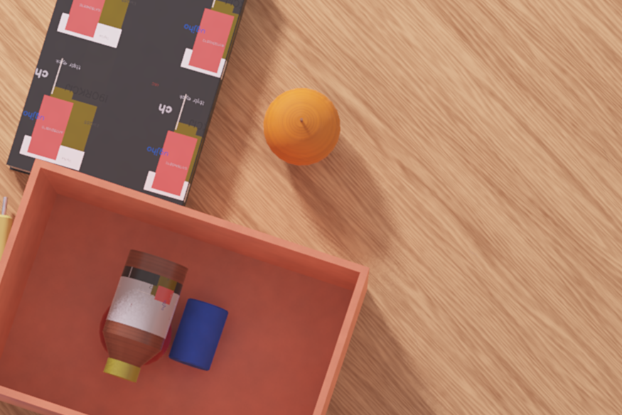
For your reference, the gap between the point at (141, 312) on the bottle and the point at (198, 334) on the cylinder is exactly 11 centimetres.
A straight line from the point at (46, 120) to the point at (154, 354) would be 30 centimetres long.
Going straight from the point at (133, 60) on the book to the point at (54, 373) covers 34 centimetres.
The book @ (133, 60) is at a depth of 331 centimetres.
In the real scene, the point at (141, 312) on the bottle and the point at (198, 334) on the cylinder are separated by 11 centimetres, point to point.
